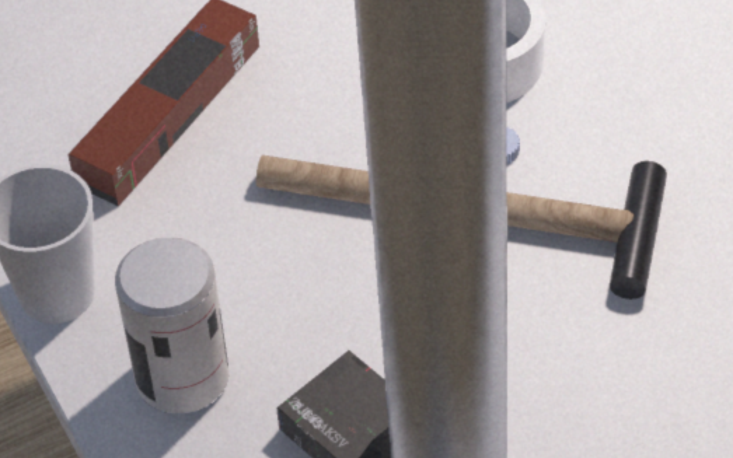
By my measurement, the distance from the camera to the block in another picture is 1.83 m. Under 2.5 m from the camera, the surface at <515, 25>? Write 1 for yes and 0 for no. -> 1
